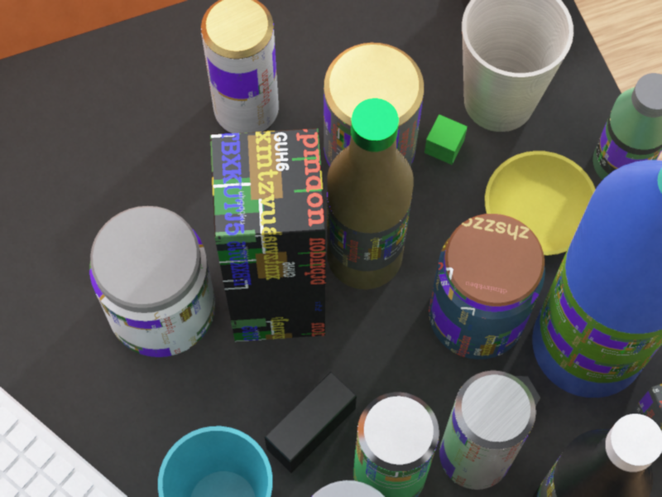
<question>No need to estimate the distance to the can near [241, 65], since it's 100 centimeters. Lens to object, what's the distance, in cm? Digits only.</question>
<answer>100</answer>
